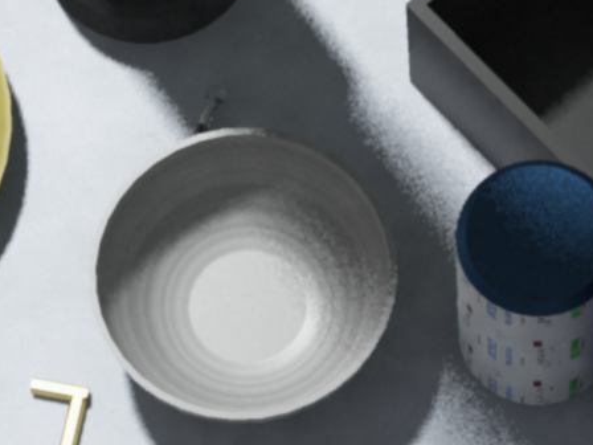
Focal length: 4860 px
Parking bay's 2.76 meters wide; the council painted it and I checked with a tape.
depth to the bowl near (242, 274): 2.05 meters.
